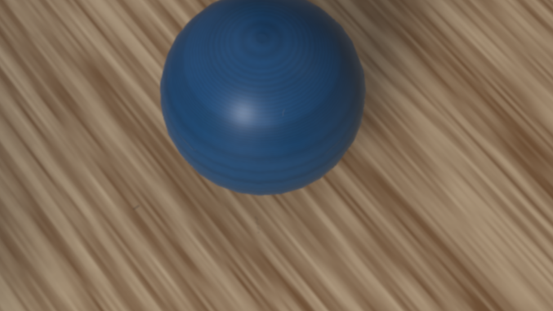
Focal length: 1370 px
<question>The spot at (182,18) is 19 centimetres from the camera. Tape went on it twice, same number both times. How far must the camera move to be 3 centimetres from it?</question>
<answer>16 centimetres</answer>
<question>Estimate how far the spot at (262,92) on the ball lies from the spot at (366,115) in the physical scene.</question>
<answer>About 2.9 centimetres</answer>
